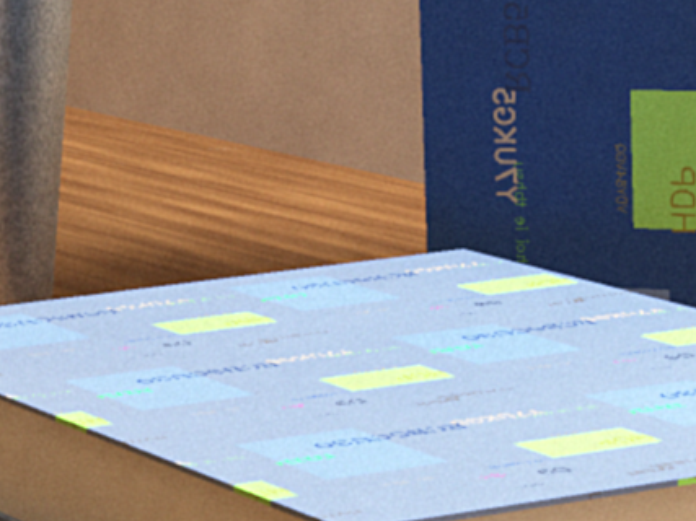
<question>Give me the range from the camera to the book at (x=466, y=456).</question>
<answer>about 23.9 inches</answer>
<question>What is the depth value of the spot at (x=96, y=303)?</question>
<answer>about 29.1 inches</answer>
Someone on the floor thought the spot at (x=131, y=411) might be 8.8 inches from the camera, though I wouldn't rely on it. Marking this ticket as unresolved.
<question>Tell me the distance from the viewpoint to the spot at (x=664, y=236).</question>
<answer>about 30.7 inches</answer>
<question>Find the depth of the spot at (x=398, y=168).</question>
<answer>about 61.9 inches</answer>
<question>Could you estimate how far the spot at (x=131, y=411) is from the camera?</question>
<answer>about 25.4 inches</answer>
